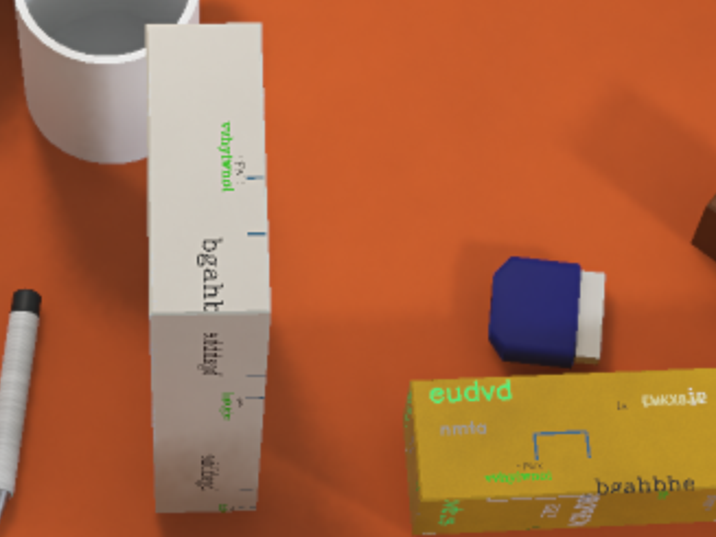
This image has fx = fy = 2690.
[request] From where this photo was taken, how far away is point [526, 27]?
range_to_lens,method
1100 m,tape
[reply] It looks closer to 1059 mm, so I'd double-check that 1100 m.
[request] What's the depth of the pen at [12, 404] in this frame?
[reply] Roughly 971 mm
